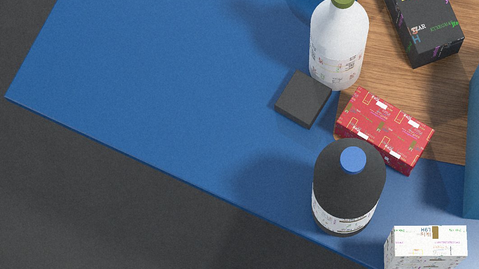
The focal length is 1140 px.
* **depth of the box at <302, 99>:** 1.62 metres
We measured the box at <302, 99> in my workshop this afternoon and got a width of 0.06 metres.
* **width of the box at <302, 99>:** 0.06 metres
